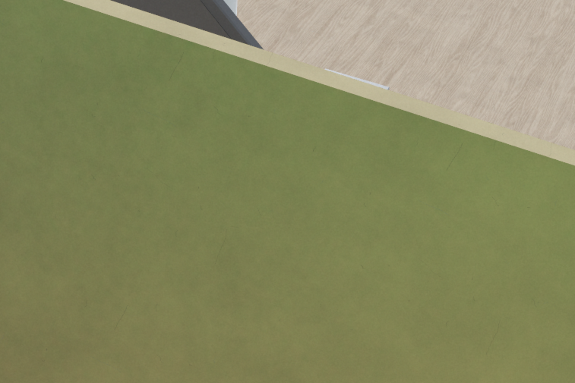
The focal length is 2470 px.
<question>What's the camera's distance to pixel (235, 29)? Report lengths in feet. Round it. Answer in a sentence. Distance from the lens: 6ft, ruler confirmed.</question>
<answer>The camera sees pixel (235, 29) at a depth of 6ft.</answer>
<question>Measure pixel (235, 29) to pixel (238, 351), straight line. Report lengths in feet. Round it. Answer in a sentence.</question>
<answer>Between pixel (235, 29) and pixel (238, 351), the distance is 1ft.</answer>
